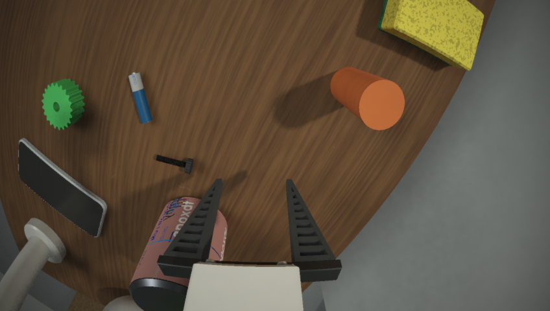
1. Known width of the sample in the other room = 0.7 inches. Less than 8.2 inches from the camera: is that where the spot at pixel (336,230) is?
Nope.
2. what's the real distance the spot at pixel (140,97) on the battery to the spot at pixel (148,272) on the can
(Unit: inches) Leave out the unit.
5.5
